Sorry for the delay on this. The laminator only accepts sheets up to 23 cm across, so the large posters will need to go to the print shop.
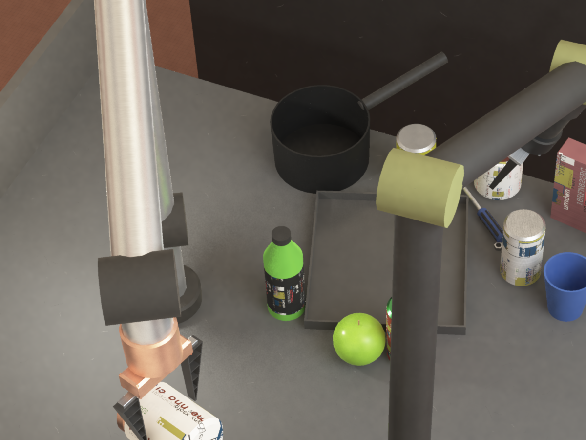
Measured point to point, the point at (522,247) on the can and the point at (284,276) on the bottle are 38 cm apart.
